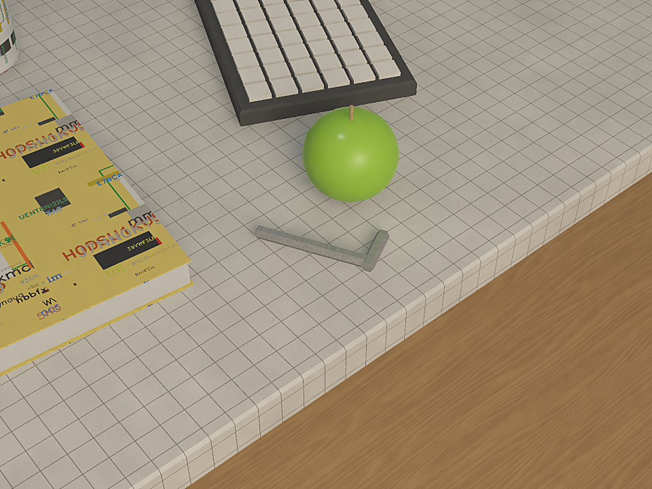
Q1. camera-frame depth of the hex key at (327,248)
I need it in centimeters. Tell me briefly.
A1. Roughly 62.1 cm from the viewpoint.

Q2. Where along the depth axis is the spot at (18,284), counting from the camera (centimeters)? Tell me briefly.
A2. Maybe 58.2 cm.

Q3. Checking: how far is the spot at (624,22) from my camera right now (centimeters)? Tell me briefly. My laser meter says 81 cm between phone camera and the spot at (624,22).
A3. 81 cm, going by the figure you gave.

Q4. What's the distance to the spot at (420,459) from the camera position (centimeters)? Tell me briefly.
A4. Depth: 147.3 cm.

